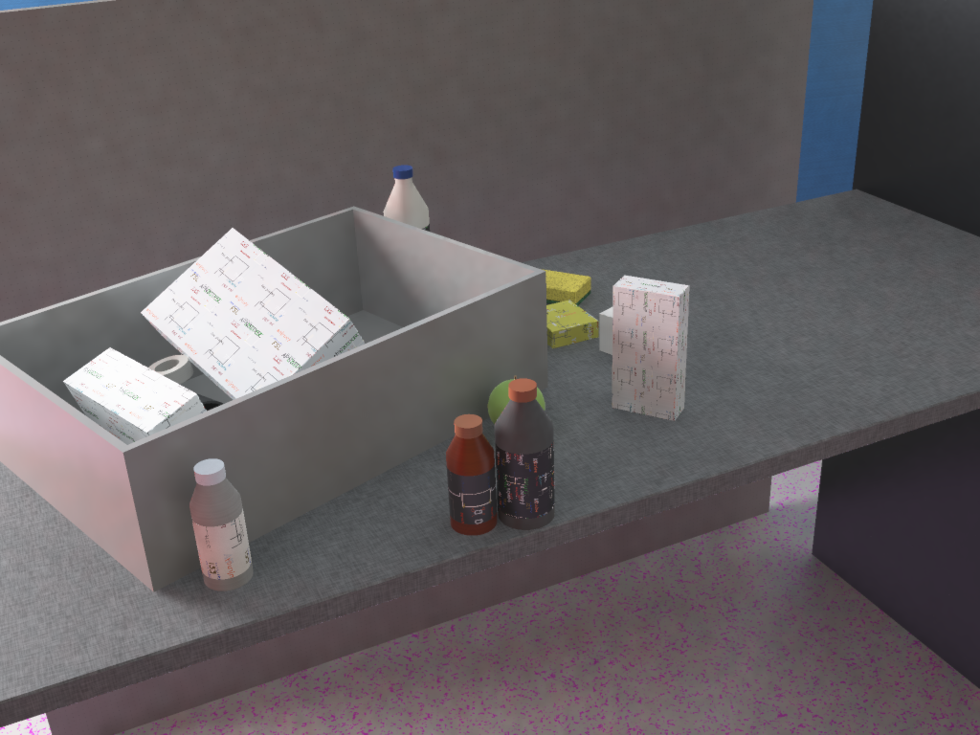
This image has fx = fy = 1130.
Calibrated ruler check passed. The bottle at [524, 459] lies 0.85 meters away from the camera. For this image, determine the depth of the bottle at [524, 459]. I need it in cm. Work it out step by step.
Depth = 85.0 cm (as stated)
There's nothing to calculate: the depth is 85.0 cm.
